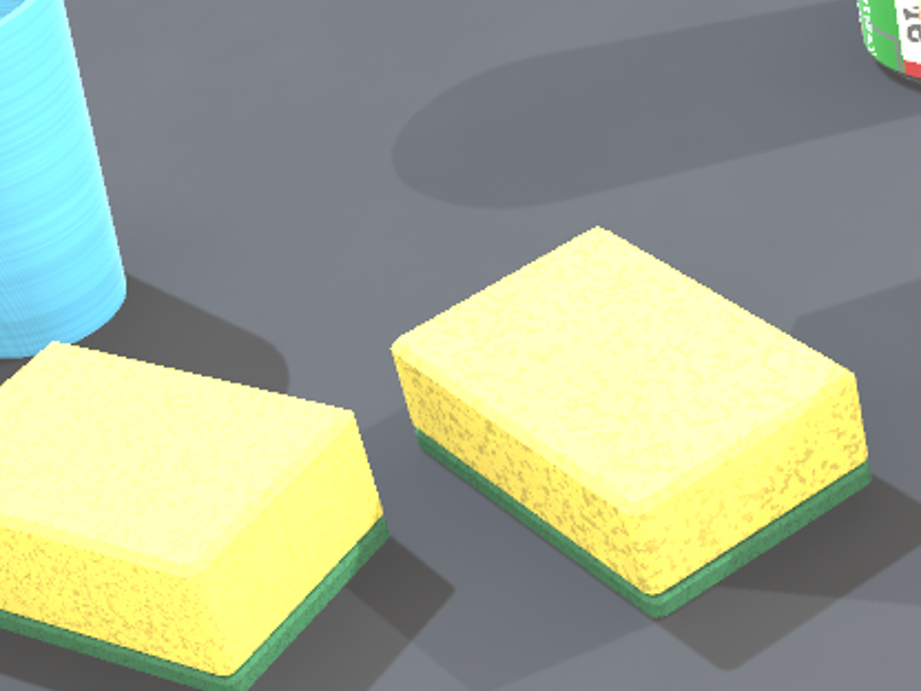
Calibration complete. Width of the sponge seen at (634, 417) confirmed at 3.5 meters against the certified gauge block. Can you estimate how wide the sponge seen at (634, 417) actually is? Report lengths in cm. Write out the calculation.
3.5 meters can't be right, so I'll go by the picture.
Distance ≈ 64.7 cm
Edge pixels: (542, 534), (718, 295)
Apparent size = √((718 - 542)² + (534 - 295)²) = 297 px
Focal length ≈ 2700 px
Physical size = distance × apparent size / focal length = 64.7 × 297 / 2700 = 7.1 cm
